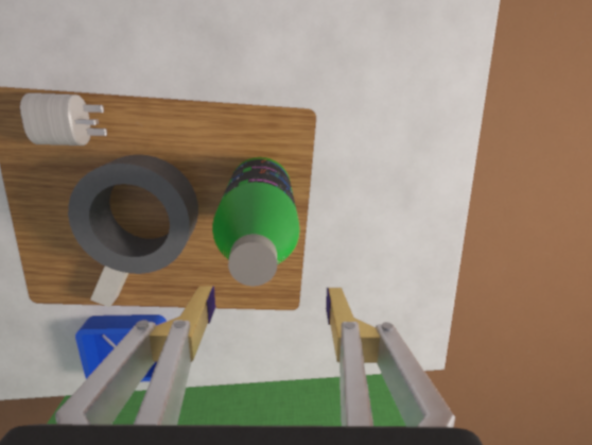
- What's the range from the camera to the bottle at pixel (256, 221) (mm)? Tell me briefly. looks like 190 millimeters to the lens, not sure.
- 240 millimeters.
